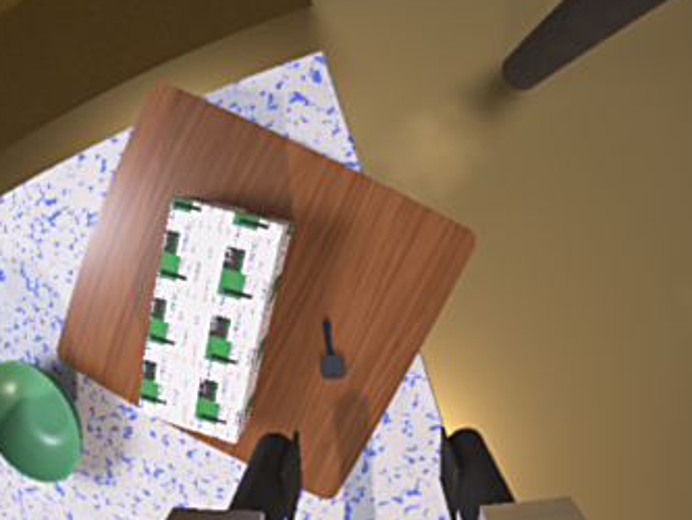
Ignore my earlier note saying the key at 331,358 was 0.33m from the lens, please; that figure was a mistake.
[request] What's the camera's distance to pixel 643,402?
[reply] Roughly 1.093m.
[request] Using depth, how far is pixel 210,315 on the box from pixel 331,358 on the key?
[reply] Roughly 0.118m.
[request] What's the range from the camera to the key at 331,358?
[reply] Roughly 0.454m.
